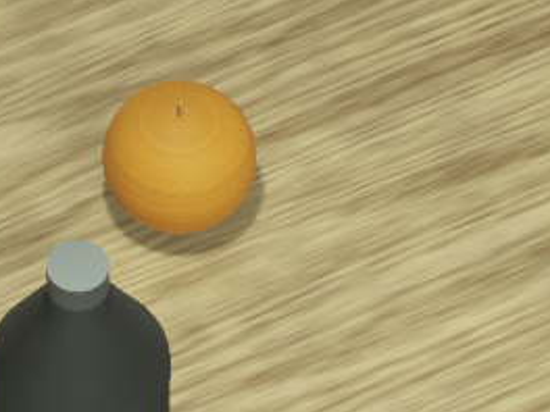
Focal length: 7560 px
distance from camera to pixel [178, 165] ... 3.91 metres
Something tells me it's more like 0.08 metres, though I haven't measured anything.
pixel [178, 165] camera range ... 3.91 metres
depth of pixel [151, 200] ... 3.92 metres
